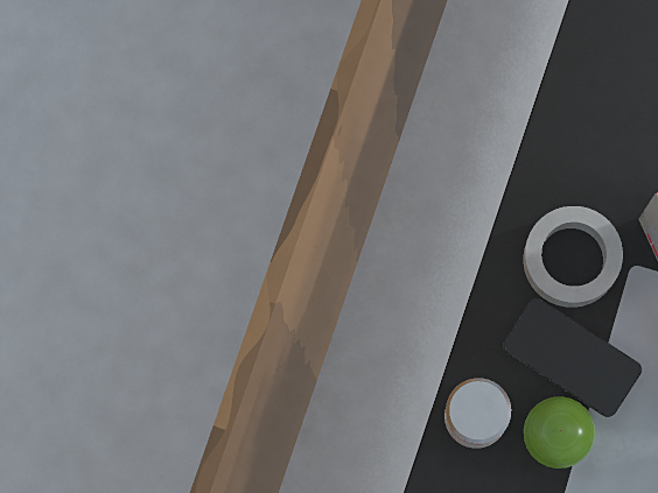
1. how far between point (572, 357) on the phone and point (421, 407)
Around 76 cm.
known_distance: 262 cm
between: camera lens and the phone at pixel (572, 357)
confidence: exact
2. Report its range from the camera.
262 cm.
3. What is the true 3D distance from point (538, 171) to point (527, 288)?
Around 14 cm.
